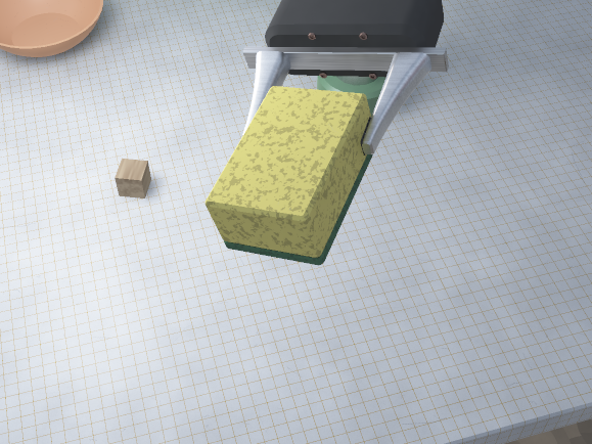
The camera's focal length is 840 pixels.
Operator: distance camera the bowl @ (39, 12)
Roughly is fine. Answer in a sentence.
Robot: The depth of the bowl @ (39, 12) is 38 in.
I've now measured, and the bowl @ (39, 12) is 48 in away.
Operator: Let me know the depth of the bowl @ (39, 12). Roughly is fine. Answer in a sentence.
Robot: The camera sees the bowl @ (39, 12) at a depth of 48 in.
